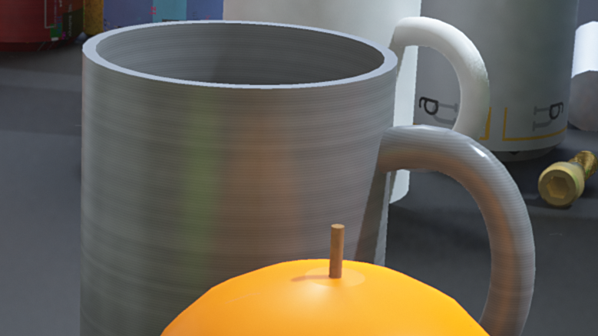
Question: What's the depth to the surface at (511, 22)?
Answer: 68 centimetres

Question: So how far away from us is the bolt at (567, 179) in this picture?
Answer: 64 centimetres

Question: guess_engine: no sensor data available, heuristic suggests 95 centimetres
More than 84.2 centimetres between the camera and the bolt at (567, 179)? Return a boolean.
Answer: false

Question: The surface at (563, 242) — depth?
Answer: 60.6 centimetres

